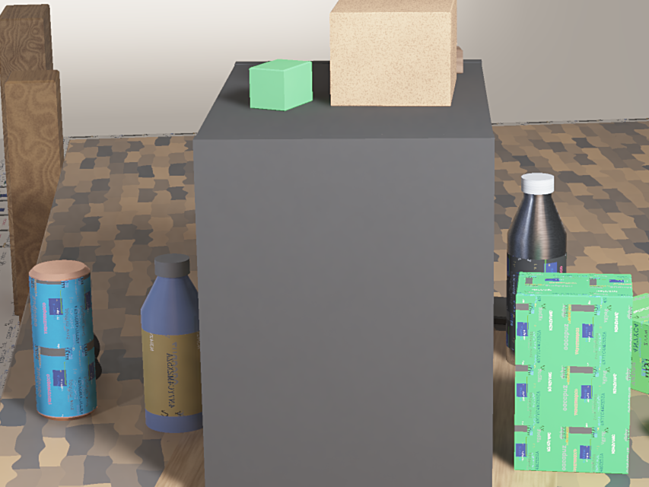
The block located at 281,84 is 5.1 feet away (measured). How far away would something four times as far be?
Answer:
20.4 feet
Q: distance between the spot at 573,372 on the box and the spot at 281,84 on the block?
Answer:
1.1 feet
